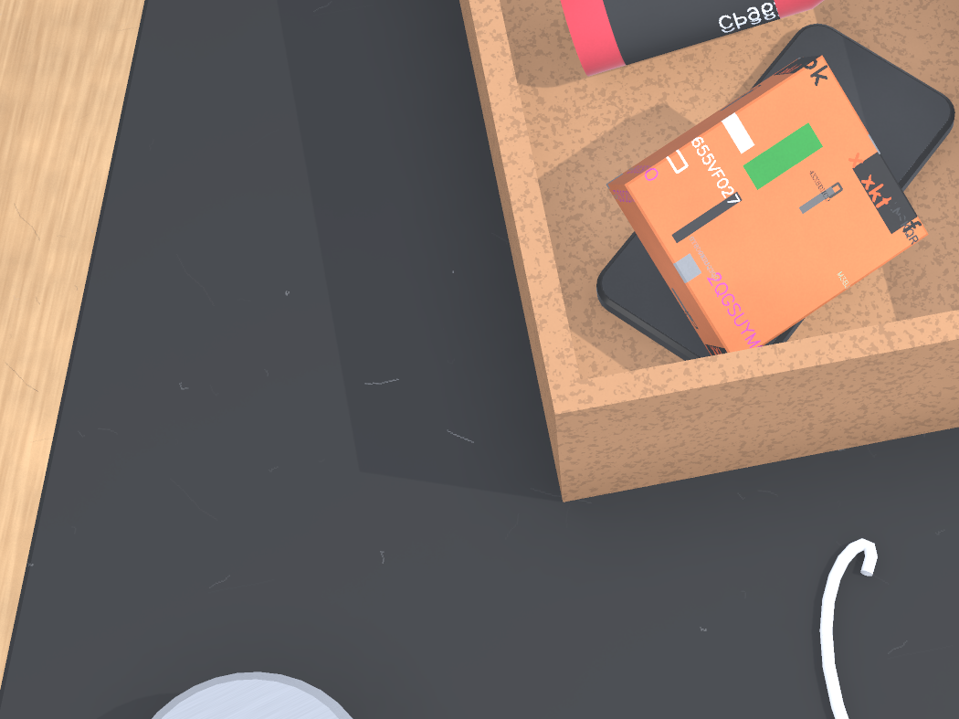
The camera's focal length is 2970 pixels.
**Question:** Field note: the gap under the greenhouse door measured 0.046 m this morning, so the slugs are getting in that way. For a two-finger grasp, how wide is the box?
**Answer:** 0.088 m

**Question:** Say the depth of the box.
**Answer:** 1.036 m

